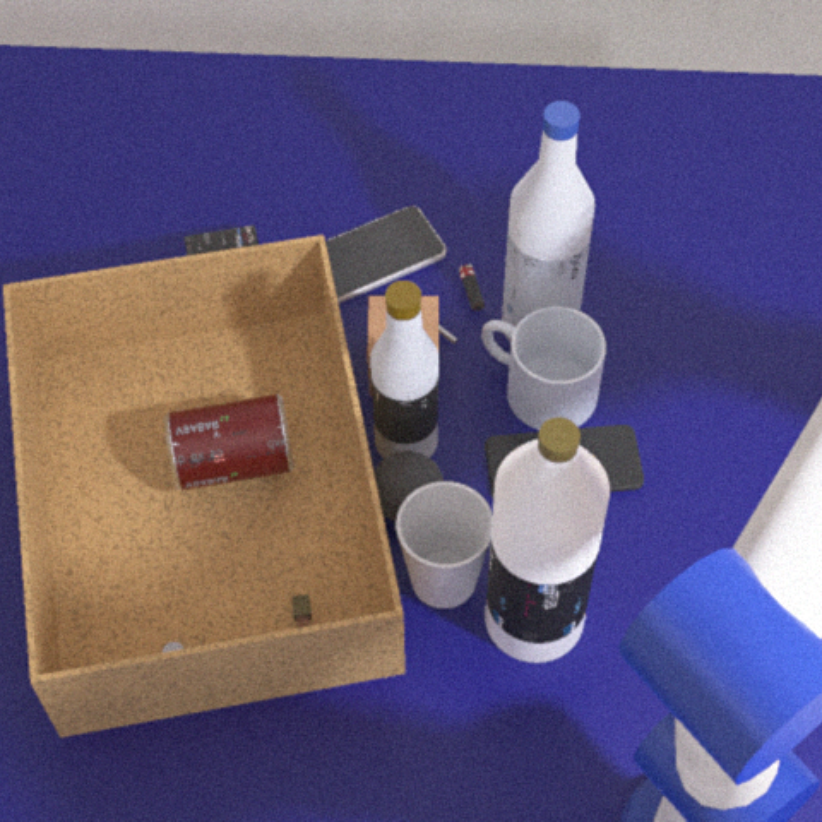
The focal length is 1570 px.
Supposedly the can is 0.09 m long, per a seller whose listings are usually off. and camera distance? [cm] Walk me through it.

Actual size ~ 10.9 cm
Opposite edges: (168, 452), (288, 432)
Size in pixels = sqrt((288 - 168)**2 + (452 - 432)**2) = 122 px
Depth = focal length * actual size / size in pixels = 1570 * 10.9 / 122 = 140.3 cm
